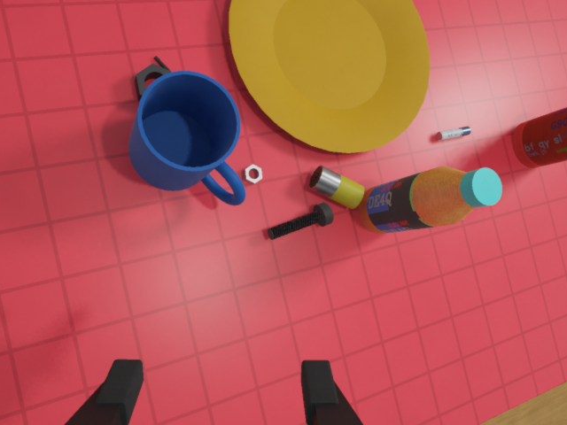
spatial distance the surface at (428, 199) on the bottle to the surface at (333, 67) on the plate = 19 cm
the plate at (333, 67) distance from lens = 51 cm
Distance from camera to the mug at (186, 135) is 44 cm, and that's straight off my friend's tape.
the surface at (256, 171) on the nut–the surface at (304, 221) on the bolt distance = 7 cm
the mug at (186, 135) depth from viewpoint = 44 cm
